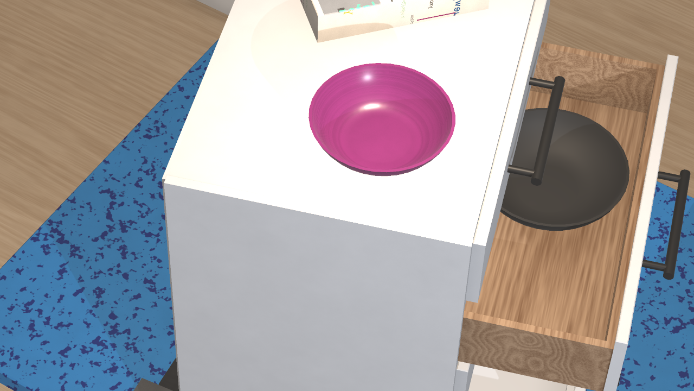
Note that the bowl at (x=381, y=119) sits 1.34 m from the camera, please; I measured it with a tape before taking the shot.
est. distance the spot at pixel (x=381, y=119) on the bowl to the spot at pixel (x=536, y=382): 0.35 m
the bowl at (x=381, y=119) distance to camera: 1.34 m
